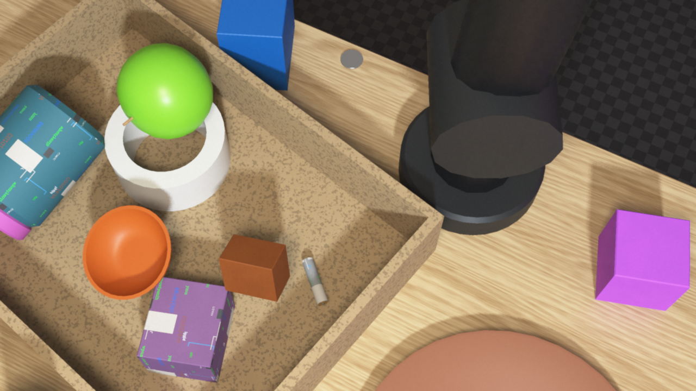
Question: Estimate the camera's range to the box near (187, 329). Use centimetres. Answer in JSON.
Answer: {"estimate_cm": 71.2}

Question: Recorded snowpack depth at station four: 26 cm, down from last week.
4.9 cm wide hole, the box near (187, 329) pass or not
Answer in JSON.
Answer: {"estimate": false}

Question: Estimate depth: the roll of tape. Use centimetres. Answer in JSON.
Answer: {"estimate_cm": 77.5}

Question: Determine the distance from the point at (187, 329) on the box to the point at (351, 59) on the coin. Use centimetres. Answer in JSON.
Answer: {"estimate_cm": 33.6}

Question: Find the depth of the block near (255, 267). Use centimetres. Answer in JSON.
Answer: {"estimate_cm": 69.3}

